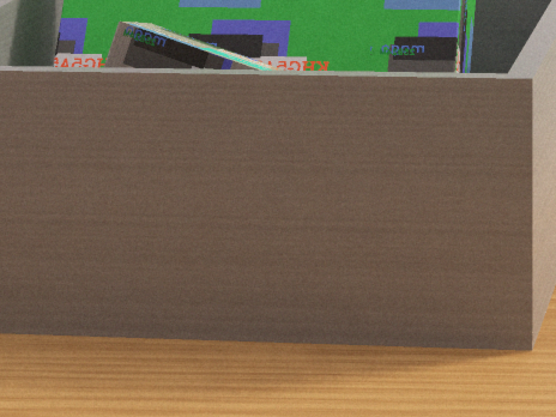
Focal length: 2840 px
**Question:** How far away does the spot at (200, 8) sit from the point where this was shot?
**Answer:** 1.45 m

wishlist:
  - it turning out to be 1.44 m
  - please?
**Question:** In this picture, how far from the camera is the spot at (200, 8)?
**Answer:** 1.45 m

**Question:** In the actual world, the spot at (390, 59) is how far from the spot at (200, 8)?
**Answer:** 0.1 m

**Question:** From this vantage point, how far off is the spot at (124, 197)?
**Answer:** 1.25 m

